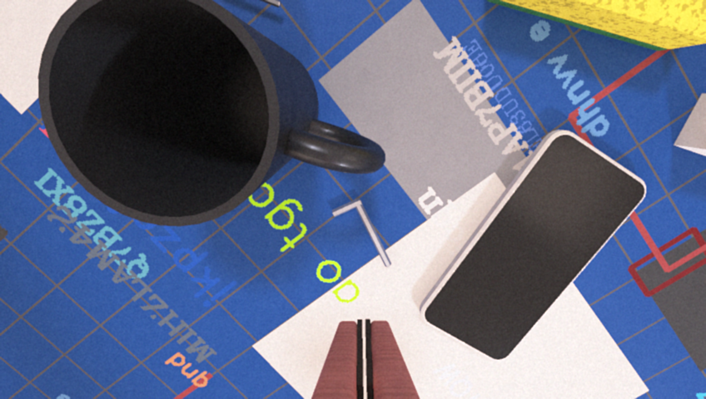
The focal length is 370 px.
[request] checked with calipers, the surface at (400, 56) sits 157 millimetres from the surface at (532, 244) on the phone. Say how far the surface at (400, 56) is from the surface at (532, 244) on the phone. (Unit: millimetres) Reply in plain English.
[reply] The stated value is 157 millimetres.
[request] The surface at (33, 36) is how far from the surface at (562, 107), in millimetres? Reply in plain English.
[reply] 344 millimetres
